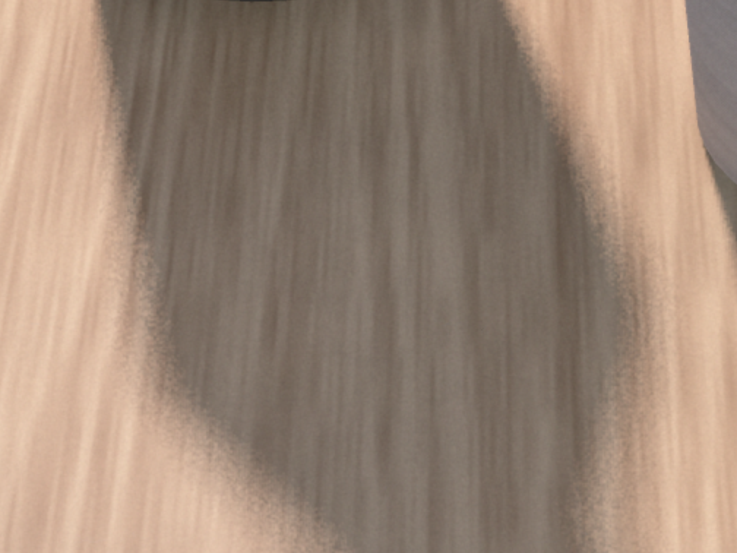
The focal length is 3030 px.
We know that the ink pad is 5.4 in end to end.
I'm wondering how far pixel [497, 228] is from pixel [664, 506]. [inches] 2.3 in.
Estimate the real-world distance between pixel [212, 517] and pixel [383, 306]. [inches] 1.8 in.
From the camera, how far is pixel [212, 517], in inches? 15.5 in.
